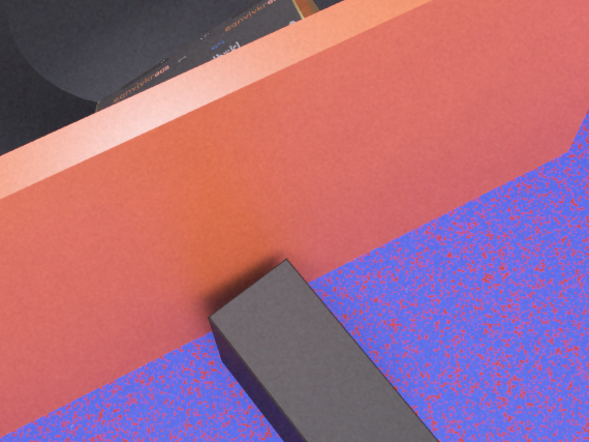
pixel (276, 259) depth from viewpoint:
49.6 cm.
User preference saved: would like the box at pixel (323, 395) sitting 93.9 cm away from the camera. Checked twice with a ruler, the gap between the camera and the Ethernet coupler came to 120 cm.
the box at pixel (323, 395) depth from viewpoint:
45.2 cm.
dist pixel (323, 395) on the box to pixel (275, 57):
16.3 cm.
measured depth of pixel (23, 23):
60 cm.
